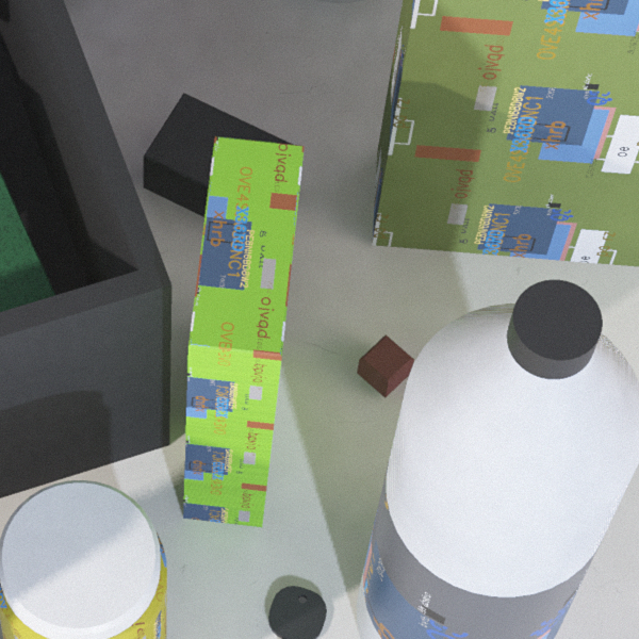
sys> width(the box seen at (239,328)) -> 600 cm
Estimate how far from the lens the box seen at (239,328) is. 93.1 cm
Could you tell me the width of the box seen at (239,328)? I think there's been a mix-up: it looks like 3.7 cm, not 600 cm.
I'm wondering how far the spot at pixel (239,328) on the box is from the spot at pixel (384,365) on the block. 19.7 cm
